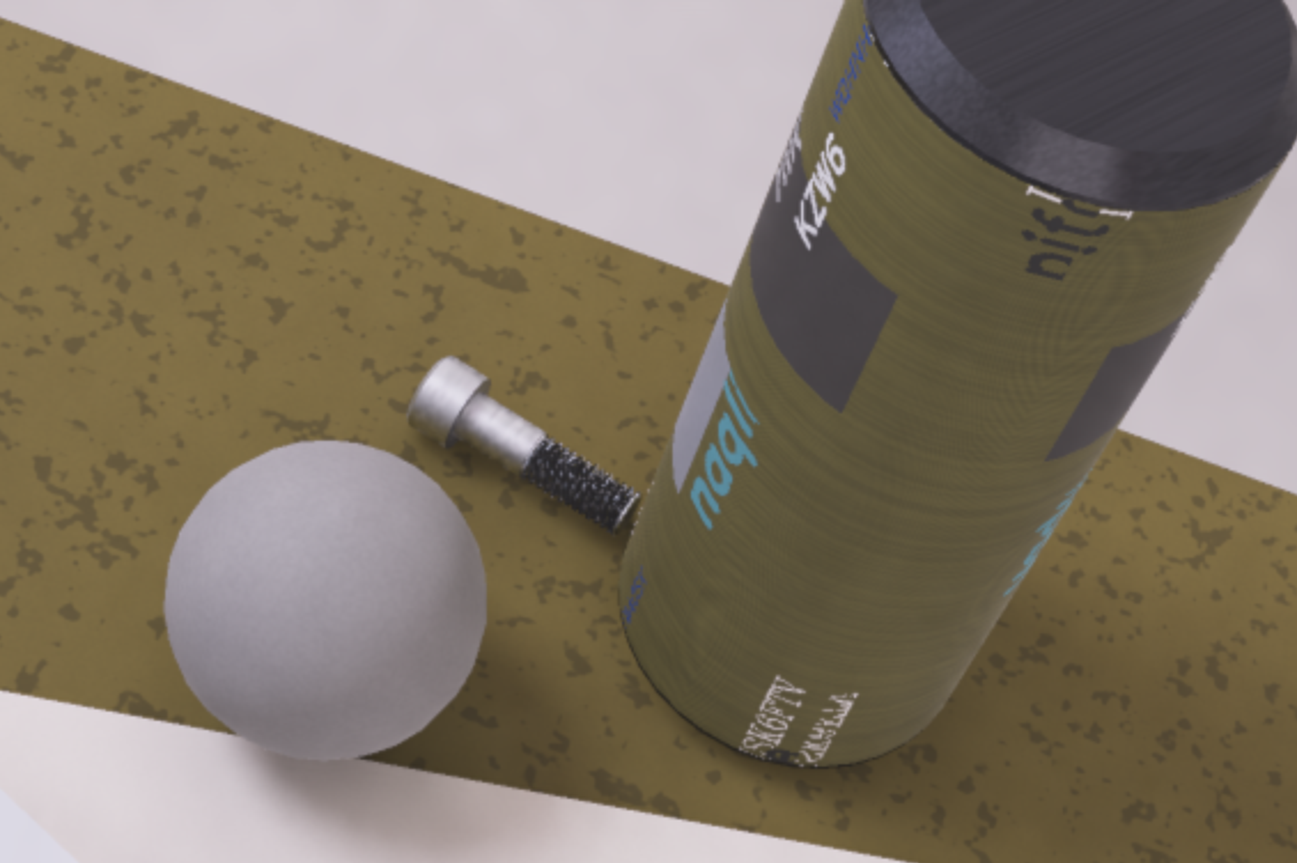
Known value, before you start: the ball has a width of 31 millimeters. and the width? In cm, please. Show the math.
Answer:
True size ≈ 3.1 cm (your figure)
Answer: 3.1 cm
